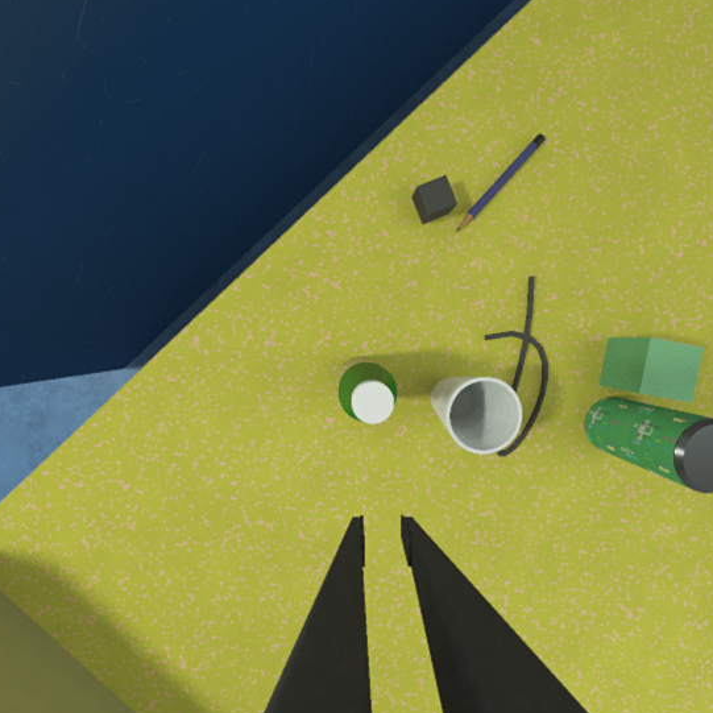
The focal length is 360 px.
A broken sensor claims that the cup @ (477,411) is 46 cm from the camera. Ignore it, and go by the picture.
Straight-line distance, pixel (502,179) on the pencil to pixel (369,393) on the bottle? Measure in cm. 30.6 cm
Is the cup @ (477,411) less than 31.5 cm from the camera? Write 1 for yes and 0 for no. 0
